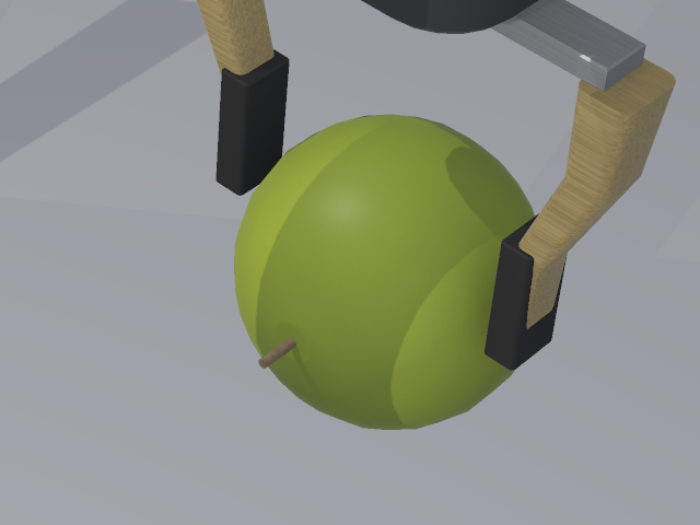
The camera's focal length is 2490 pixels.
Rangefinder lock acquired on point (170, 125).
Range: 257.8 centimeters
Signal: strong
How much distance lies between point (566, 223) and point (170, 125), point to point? 201.6 centimeters.
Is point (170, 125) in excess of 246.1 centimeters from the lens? Yes.
